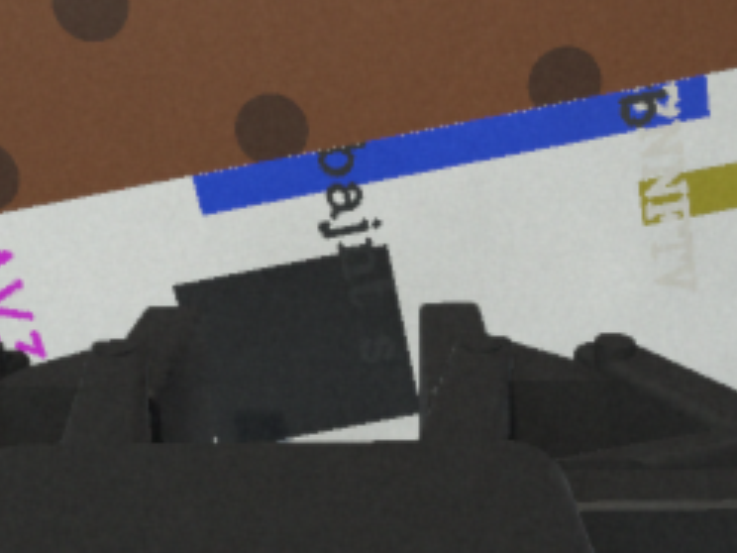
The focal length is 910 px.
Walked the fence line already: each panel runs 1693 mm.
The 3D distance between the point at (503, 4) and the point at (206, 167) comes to 52 mm.
